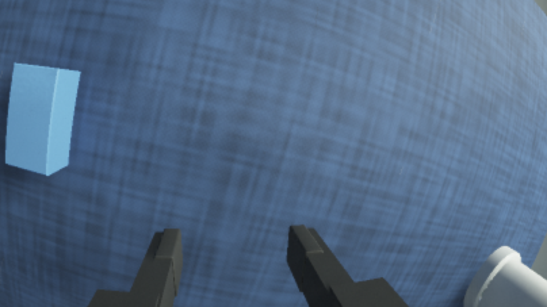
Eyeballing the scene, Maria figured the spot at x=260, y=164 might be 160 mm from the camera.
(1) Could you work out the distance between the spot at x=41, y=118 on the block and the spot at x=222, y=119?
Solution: 104 mm
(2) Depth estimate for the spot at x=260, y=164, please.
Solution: 178 mm
